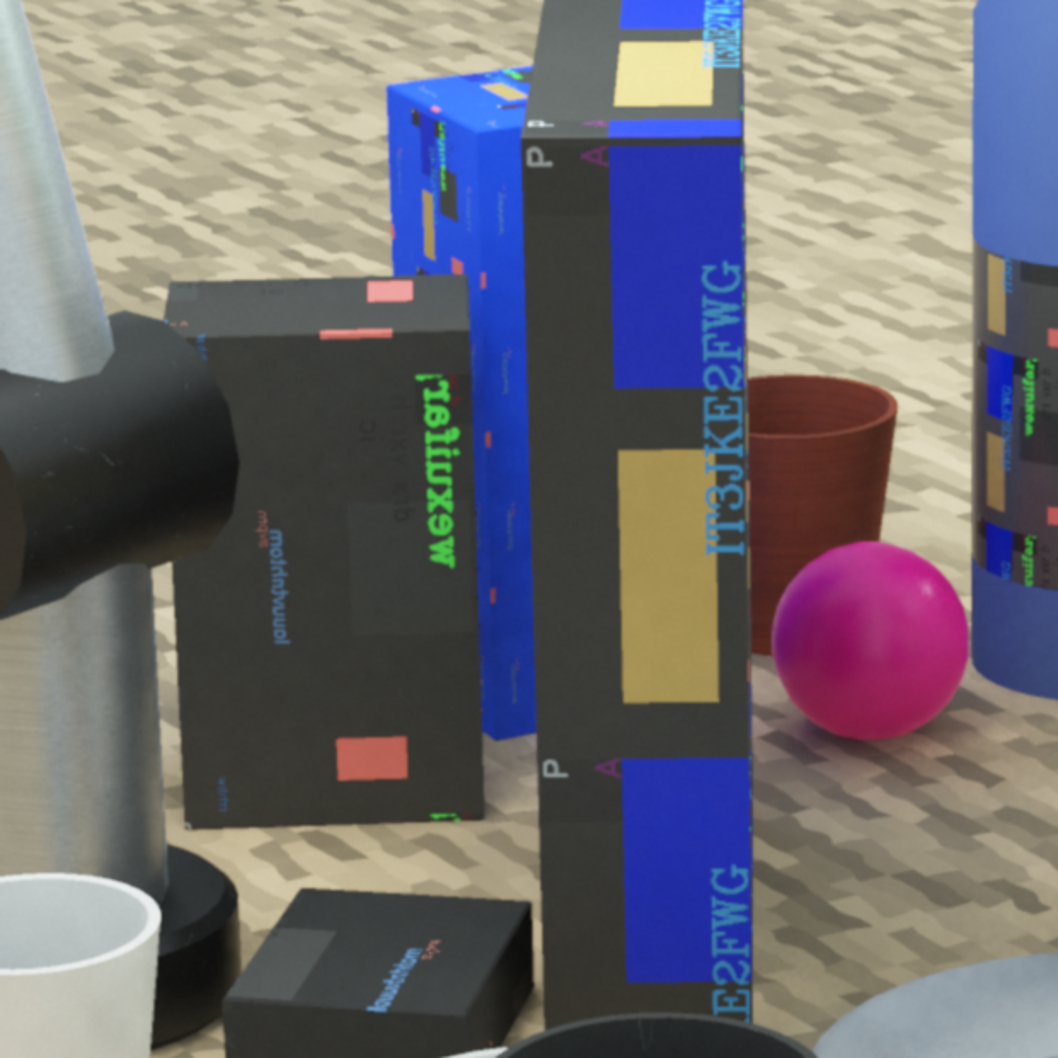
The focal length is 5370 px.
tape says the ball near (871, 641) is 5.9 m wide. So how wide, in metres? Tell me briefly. Roughly 0.07 m. The 5.9 m figure must have the wrong number or unit.
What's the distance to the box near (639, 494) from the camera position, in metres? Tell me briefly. The camera is 1.51 m from the box near (639, 494).
